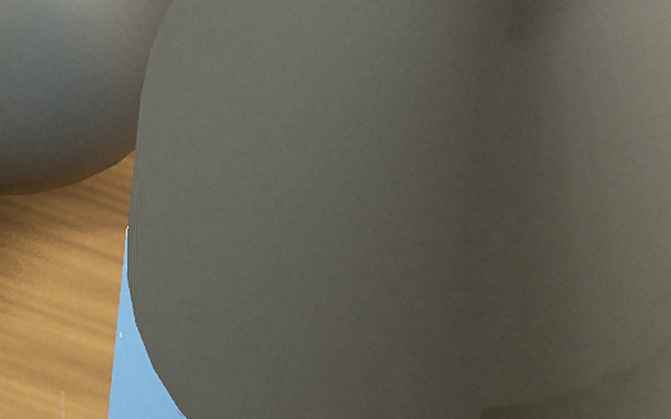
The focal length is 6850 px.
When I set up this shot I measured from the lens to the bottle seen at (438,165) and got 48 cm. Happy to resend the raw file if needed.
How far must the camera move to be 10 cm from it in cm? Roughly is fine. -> 38 cm
